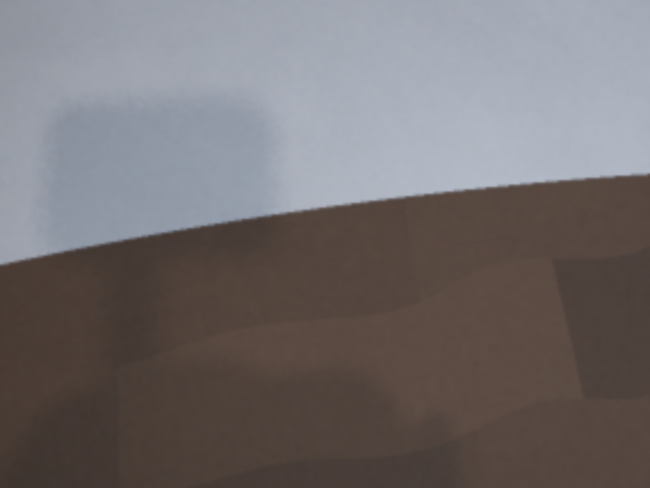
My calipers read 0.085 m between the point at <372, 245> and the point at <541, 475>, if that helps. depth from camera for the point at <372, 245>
approximately 0.194 m
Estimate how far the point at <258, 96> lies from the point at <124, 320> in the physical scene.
approximately 0.078 m
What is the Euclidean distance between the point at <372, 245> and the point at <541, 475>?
0.085 m
